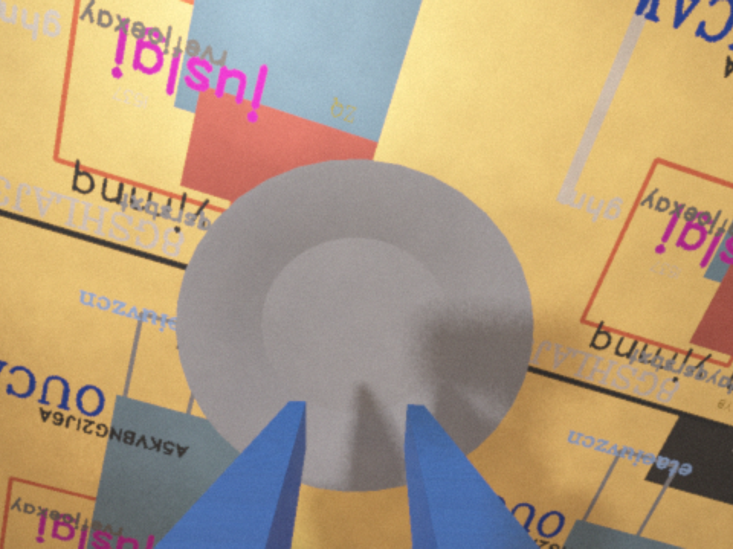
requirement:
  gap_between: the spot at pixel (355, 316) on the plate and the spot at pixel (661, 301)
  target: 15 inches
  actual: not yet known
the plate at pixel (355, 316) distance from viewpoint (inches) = 8.7
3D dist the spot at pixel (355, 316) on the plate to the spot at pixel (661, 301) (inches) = 5.6
